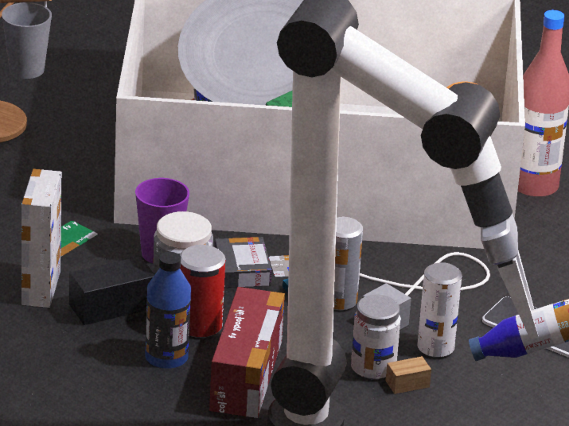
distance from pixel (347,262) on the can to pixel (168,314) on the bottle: 0.3 m
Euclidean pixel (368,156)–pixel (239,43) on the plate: 0.33 m
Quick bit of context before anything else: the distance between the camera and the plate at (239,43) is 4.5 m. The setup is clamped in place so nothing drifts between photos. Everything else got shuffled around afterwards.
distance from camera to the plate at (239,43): 4.5 m
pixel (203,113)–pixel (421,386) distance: 0.54 m
